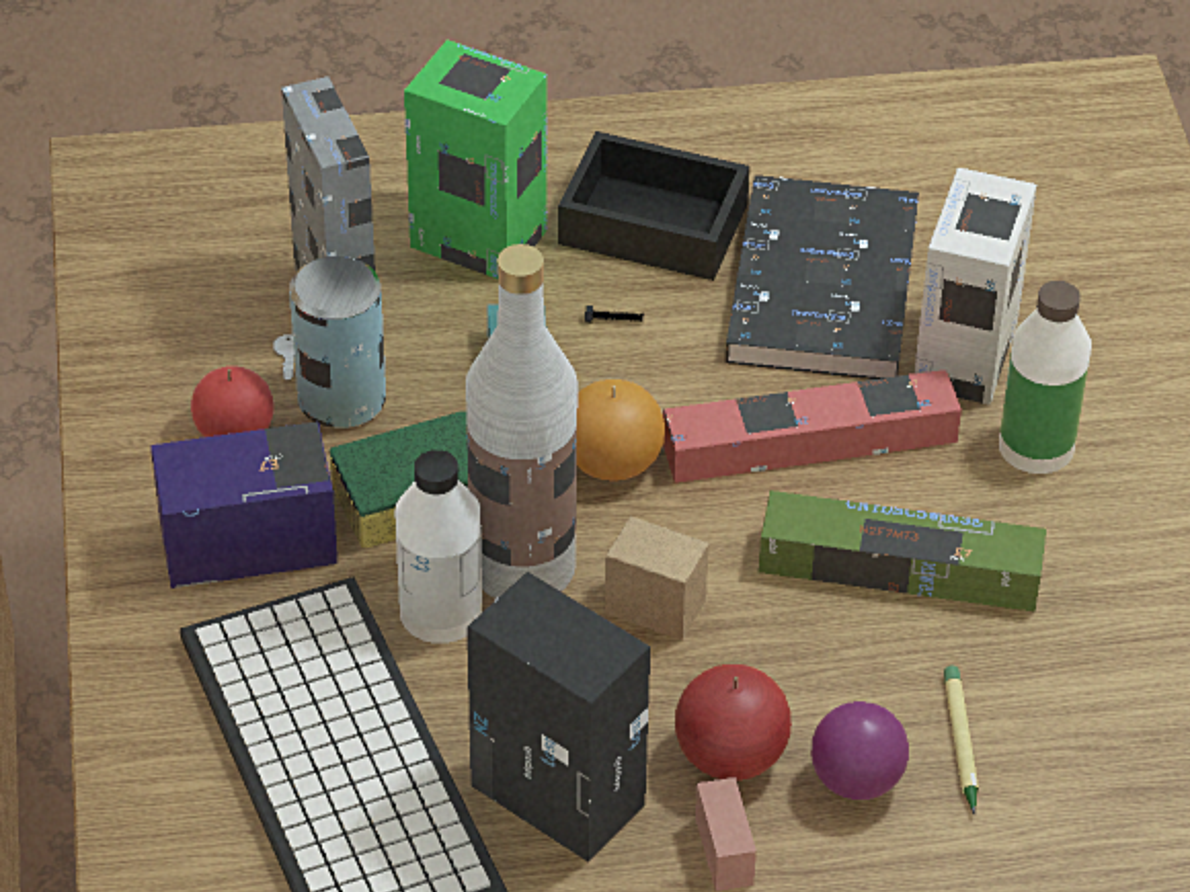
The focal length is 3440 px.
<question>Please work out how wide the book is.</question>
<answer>0.13 metres</answer>
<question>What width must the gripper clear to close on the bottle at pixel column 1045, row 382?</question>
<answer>0.05 metres</answer>
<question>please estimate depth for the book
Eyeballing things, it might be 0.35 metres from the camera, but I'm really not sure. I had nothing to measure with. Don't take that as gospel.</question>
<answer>2.66 metres</answer>
